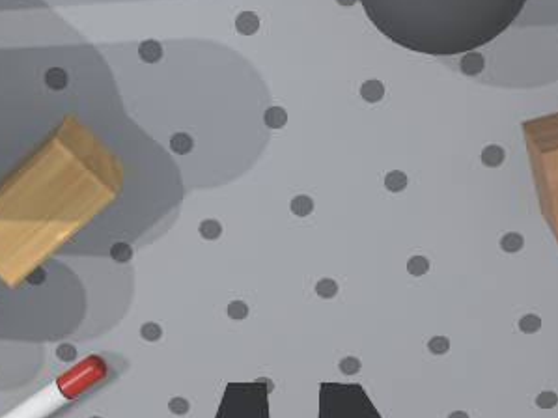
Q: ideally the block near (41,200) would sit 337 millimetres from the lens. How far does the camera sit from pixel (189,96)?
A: 294 millimetres.
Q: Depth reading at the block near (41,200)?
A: 280 millimetres.
